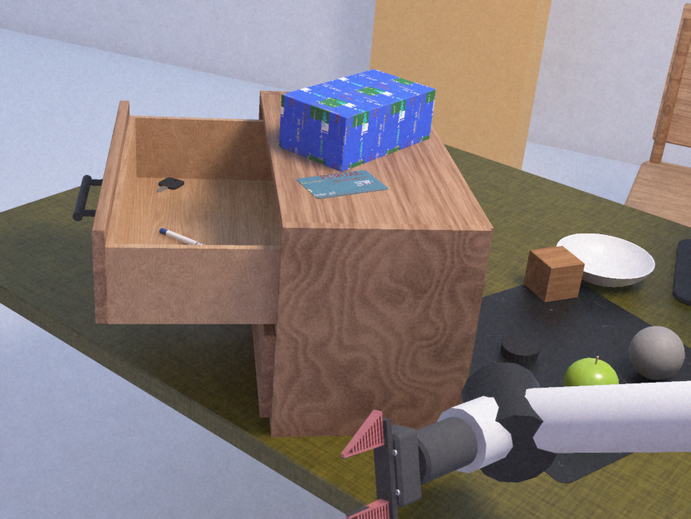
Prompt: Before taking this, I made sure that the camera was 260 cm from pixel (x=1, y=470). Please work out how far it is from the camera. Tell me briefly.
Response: That's 260 cm.

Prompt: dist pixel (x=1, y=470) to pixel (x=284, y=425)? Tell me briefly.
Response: Straight line: 147 cm.

